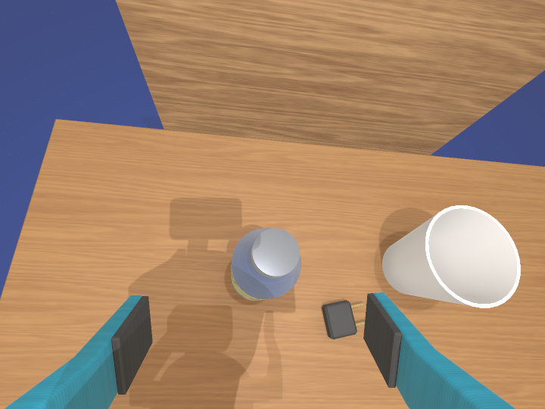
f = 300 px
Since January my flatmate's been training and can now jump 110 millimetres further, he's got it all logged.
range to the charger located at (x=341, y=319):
318 millimetres
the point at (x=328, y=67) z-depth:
657 millimetres
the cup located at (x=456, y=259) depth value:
327 millimetres
